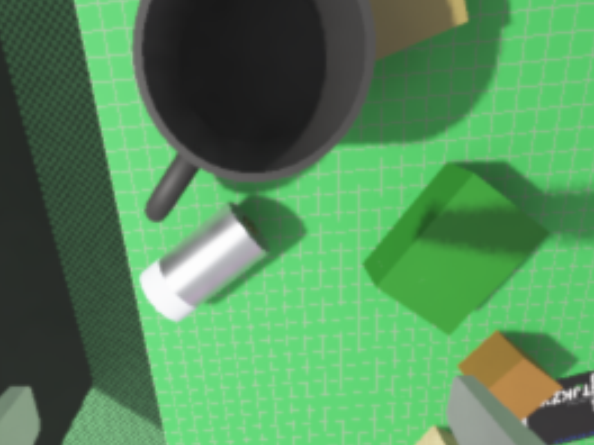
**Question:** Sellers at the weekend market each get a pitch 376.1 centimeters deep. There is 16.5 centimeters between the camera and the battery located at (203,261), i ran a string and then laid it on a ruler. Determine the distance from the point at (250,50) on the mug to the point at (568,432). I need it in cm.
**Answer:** 22

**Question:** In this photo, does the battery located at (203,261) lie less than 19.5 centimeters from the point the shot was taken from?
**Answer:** yes

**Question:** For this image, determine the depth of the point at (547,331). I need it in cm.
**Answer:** 21.3

